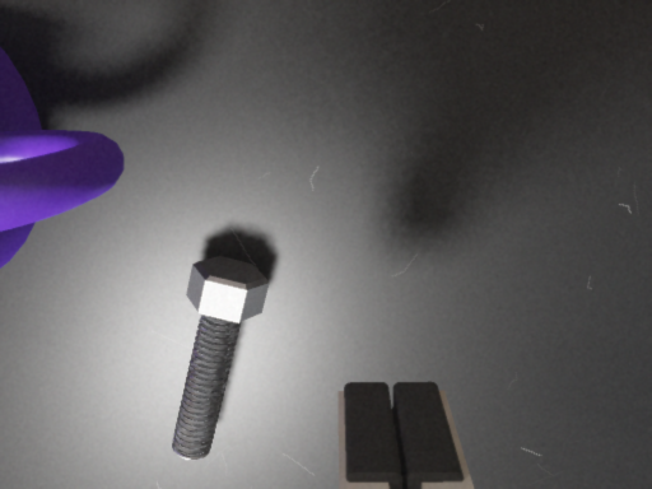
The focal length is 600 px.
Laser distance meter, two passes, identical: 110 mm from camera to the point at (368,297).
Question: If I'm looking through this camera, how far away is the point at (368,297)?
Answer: 110 mm.

